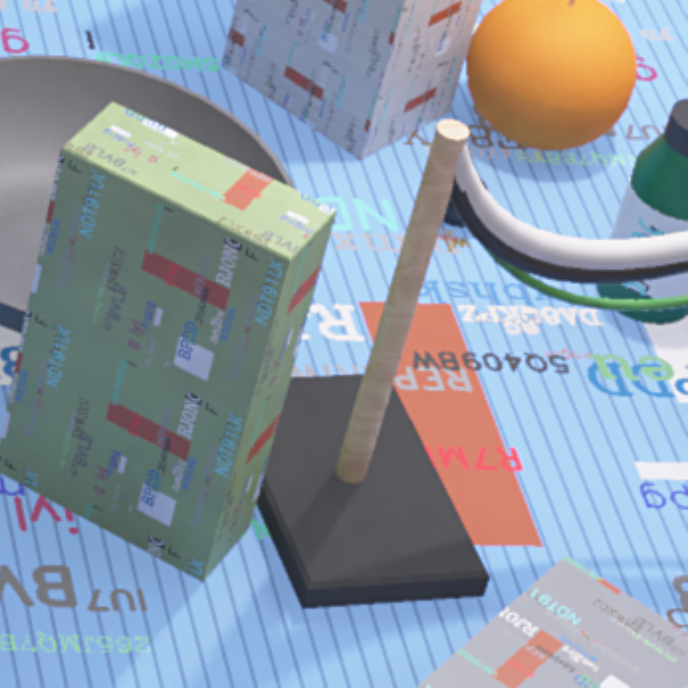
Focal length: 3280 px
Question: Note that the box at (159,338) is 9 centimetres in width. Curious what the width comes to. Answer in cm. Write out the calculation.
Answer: Real size = 9.0 cm (given)
Answer: 9.0 cm
